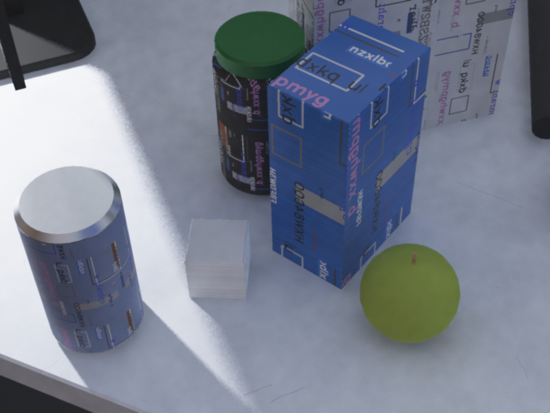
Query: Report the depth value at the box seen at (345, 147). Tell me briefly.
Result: About 57cm.
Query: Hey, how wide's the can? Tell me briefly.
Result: About 6cm.
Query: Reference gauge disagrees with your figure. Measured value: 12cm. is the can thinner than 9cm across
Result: No.
